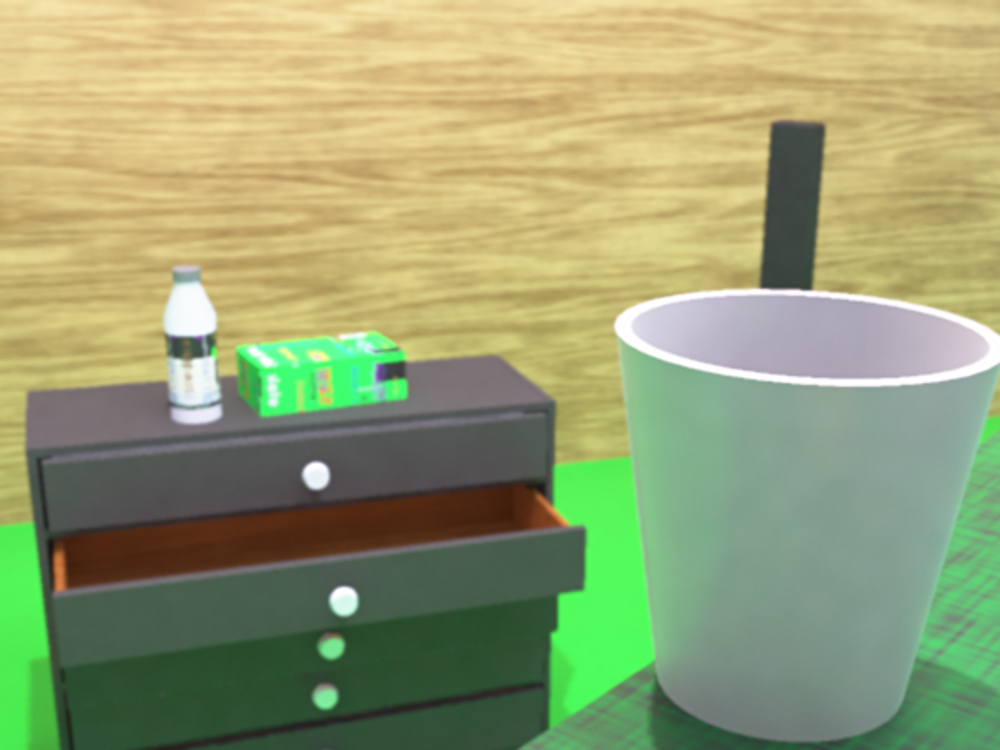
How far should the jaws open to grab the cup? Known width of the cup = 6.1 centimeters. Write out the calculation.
True size: about 6.1 cm (your figure)
There's nothing to calculate: the width is 6.1 cm.
